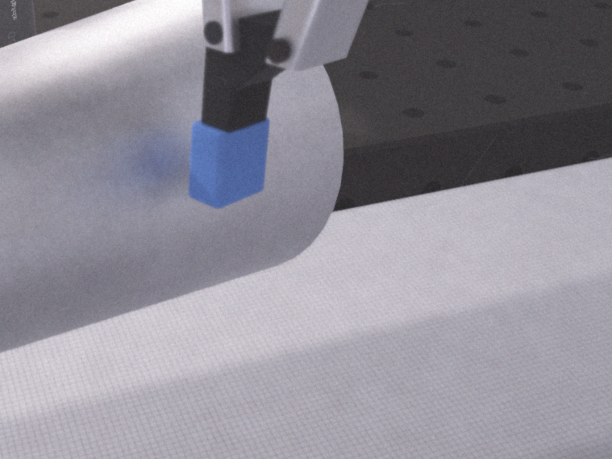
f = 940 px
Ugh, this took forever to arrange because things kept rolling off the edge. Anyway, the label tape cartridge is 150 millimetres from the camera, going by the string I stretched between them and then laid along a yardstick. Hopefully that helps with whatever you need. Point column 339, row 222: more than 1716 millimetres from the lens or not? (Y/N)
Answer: Y
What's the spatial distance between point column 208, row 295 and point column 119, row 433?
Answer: 384 millimetres
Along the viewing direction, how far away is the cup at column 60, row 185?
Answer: 184 millimetres
